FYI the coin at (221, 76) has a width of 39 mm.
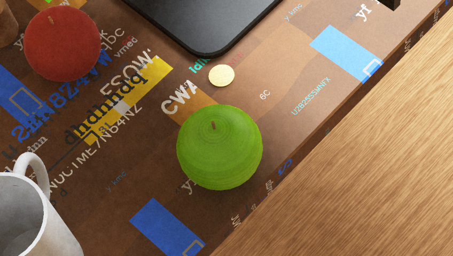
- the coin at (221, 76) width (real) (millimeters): 39
